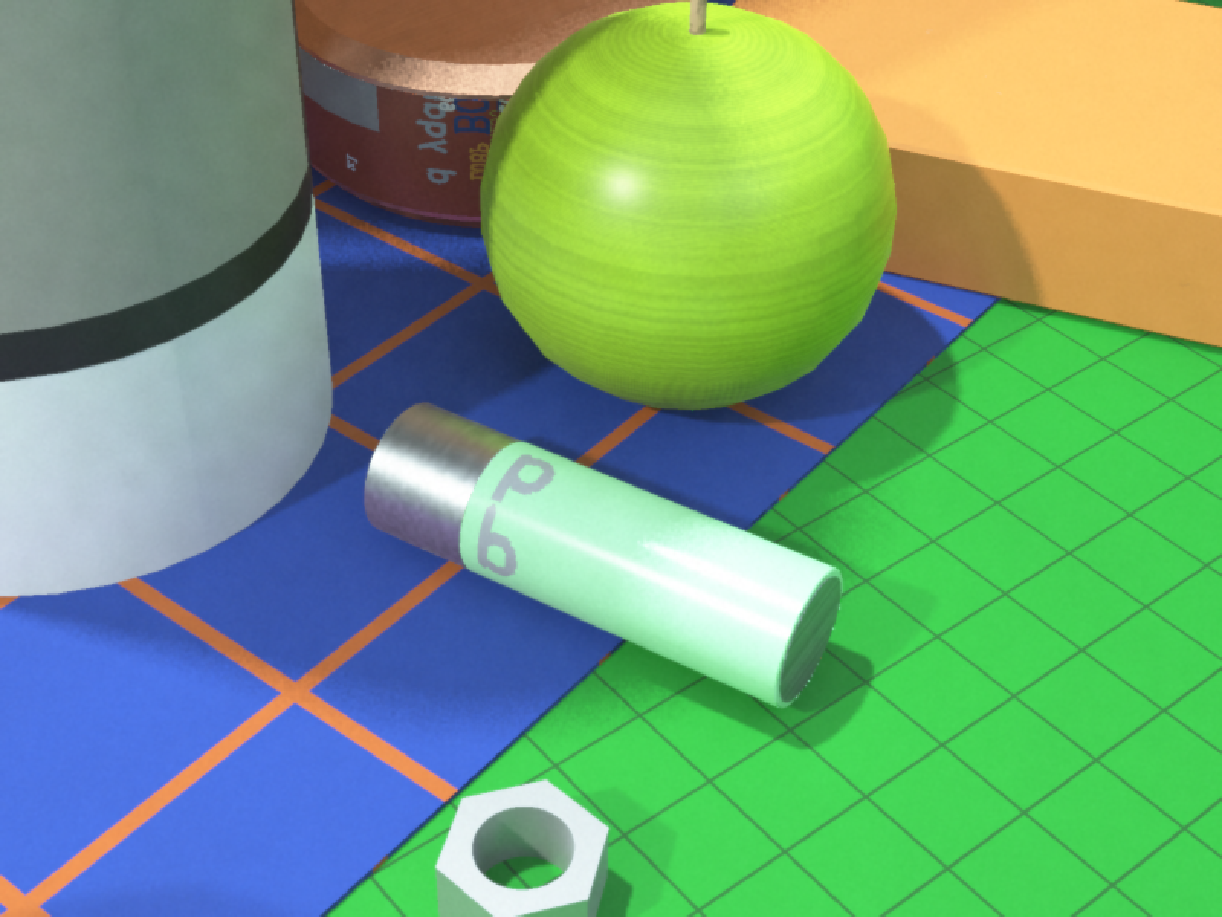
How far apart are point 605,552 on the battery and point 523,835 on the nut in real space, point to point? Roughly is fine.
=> Roughly 4 cm
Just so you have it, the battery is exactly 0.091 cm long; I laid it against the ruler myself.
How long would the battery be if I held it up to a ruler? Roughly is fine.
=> It looks closer to 7 cm, so I'd double-check that 0.091 cm.
